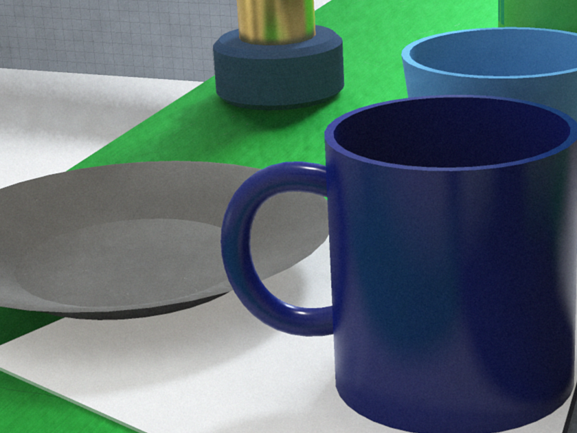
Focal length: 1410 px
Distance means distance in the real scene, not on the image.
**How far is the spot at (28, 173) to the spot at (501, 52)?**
Approx. 251 cm.

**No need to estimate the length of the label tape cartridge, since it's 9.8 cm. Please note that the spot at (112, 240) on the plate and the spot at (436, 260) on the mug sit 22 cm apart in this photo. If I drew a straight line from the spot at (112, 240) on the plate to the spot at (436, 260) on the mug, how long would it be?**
22 cm.

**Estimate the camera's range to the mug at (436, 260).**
Approx. 42 cm.

